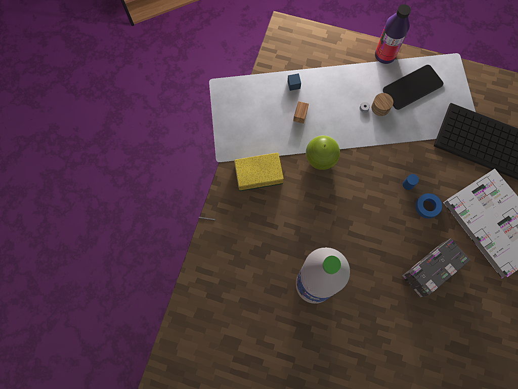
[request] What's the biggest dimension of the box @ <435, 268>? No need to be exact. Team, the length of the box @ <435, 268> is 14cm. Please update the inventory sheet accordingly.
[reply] Based on your figure, 14cm.
